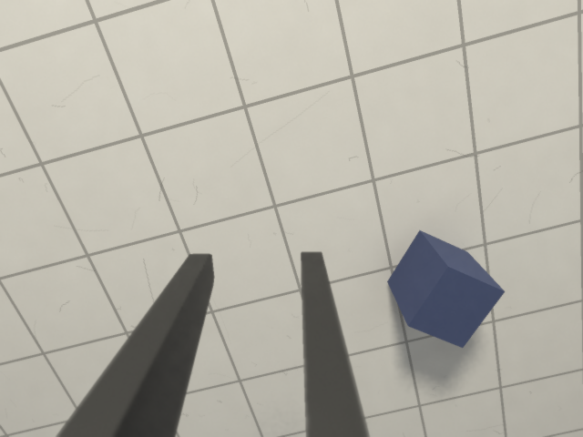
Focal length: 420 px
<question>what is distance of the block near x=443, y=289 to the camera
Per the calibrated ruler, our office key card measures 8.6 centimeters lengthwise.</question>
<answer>about 18.4 centimeters</answer>
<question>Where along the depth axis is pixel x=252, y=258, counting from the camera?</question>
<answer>about 22 centimeters</answer>
